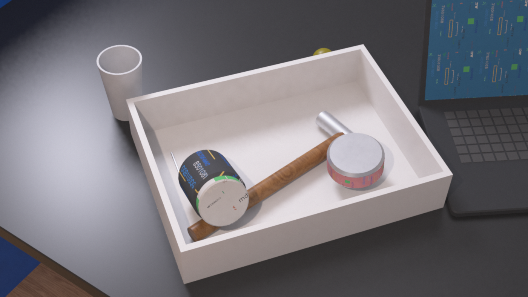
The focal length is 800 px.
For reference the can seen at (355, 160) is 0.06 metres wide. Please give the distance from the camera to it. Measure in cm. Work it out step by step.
Physical size = 6.0 cm (your figure)
Edges: (327, 160), (384, 160)
Size in pixels = 384 - 327 = 57 px
Distance from the camera = focal length × physical size / size in pixels = 800 × 6.0 / 57 = 84.2 cm
